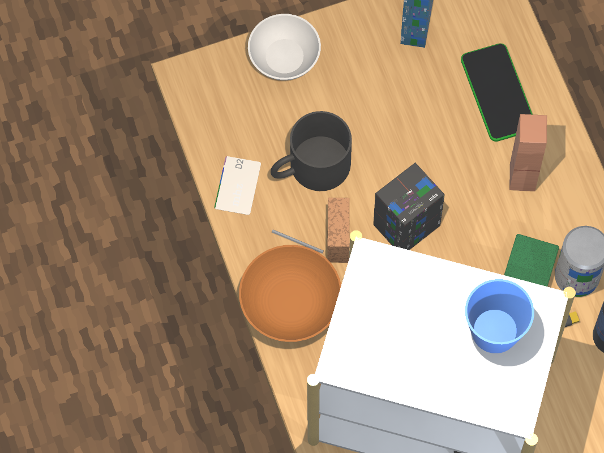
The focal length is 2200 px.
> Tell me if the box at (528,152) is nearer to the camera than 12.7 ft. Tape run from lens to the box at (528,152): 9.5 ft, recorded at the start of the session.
Yep
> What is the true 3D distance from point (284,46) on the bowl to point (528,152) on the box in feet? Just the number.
1.3
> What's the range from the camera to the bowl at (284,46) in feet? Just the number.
10.2
